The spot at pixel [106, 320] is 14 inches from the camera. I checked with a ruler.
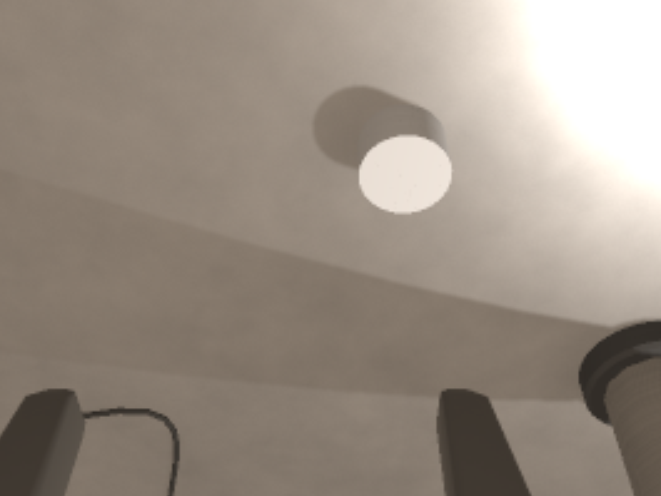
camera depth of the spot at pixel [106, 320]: 14 inches
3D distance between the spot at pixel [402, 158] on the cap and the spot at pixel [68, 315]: 7 inches
